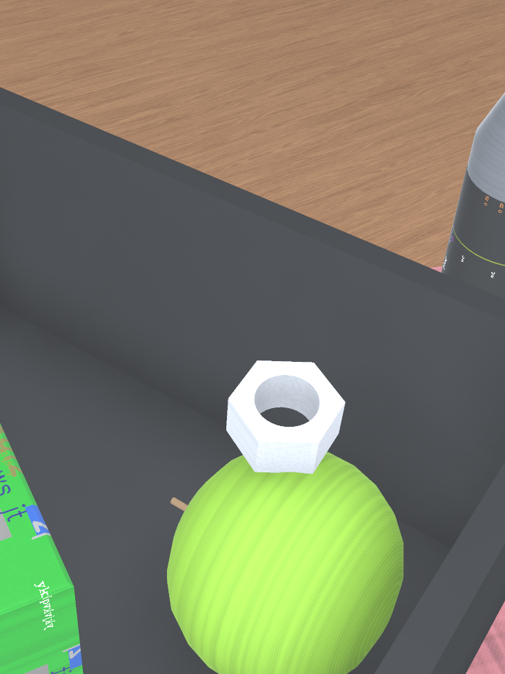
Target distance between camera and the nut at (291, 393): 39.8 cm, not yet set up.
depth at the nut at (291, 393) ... 31.8 cm
